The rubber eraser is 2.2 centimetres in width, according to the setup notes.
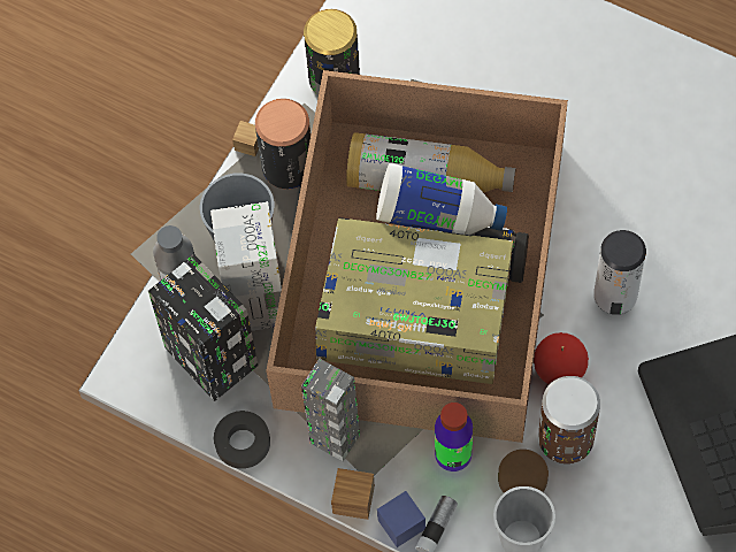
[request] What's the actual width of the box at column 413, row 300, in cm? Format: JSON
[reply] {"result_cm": 21}
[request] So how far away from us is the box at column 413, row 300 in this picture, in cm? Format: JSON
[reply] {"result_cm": 250}
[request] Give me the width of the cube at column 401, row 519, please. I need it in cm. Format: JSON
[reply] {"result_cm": 5}
